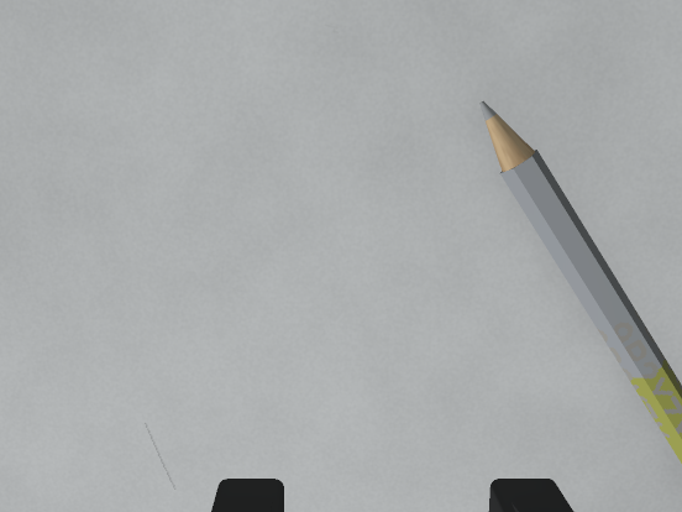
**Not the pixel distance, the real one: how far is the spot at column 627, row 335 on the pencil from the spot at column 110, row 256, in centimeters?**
About 10 cm.

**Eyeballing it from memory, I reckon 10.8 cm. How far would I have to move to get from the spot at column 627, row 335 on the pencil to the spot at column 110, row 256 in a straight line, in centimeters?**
About 10 cm.

